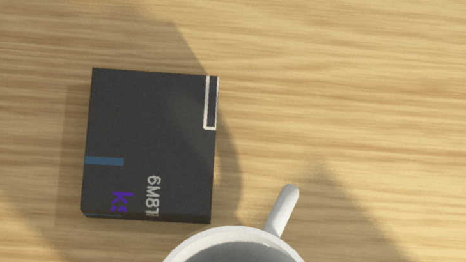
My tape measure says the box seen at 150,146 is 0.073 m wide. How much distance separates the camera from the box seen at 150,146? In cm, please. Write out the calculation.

Actual span = 7.3 cm (from the question)
Edge pixels: (86, 142), (214, 150)
Apparent span = √((214 - 86)² + (150 - 142)²) = 128 px
Focal length ≈ 900 px
Depth = focal length · actual span / apparent span = 900 · 7.3 / 128 = 51.3 cm
